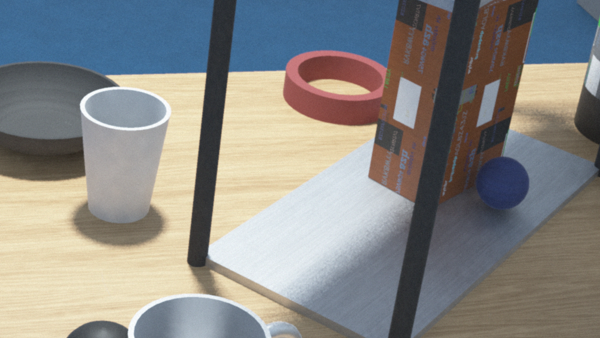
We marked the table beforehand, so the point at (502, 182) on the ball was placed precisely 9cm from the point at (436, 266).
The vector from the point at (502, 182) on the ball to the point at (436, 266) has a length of 9cm.
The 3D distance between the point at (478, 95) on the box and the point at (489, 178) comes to 6cm.
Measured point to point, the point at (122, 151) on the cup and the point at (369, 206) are 19cm apart.
